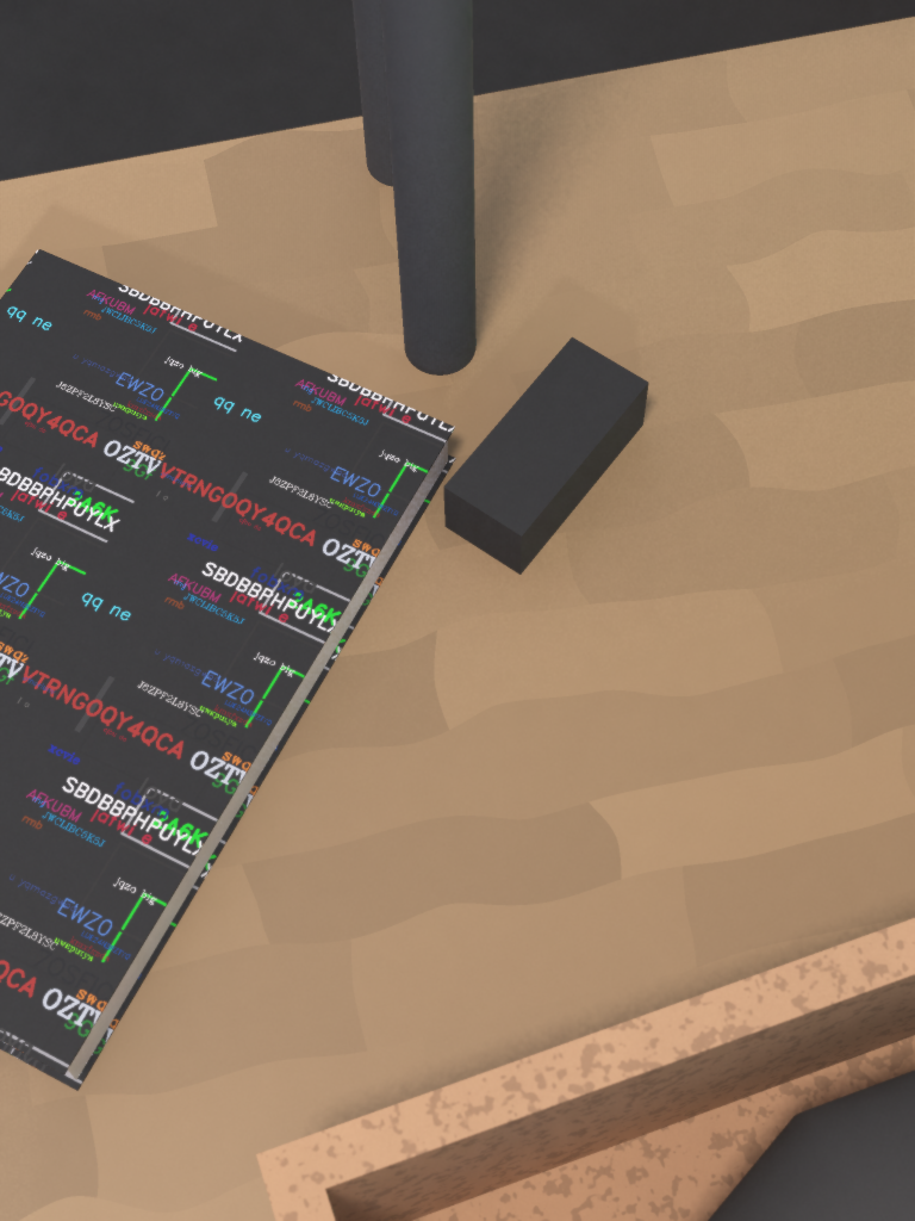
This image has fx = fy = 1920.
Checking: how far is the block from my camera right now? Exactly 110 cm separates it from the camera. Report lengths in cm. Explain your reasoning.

Distance from the camera = 110.0 cm (given)
So the depth is 110.0 cm.
